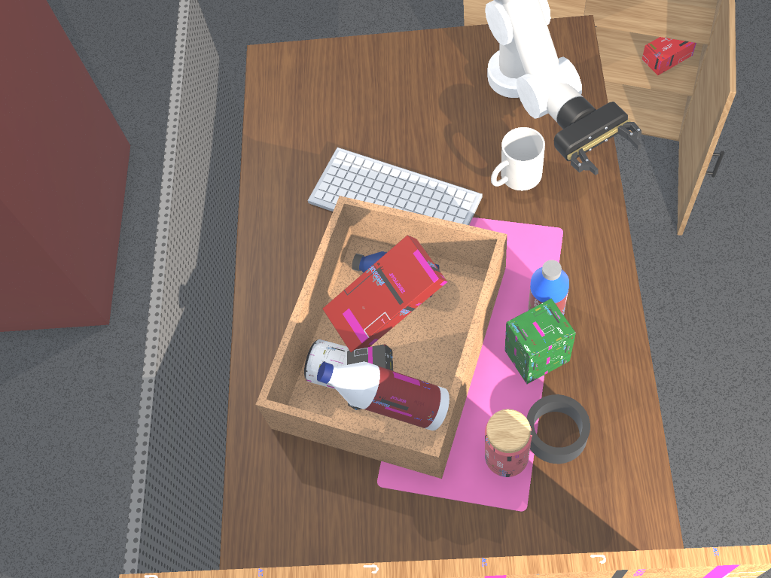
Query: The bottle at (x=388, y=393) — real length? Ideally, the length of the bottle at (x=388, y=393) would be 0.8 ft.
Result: It measures roughly 0.7 ft.
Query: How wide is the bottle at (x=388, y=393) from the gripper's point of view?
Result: 0.2 ft wide.
